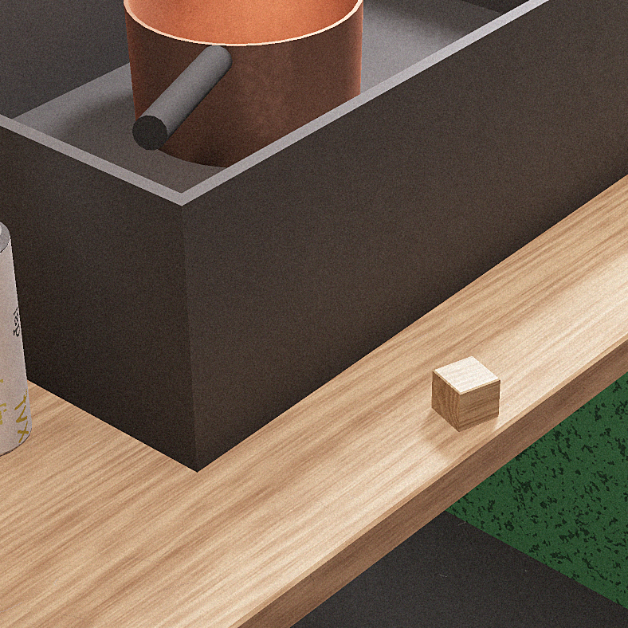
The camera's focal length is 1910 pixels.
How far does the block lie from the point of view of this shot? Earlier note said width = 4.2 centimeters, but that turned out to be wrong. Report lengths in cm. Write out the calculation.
True size ≈ 4.4 cm
Edge pixels: (431, 406), (500, 381)
Size in pixels = √((500 − 431)² + (406 − 381)²) = 73 px
Depth = focal length × true size ÷ size in pixels = 1910 × 4.4 ÷ 73 = 115.1 cm
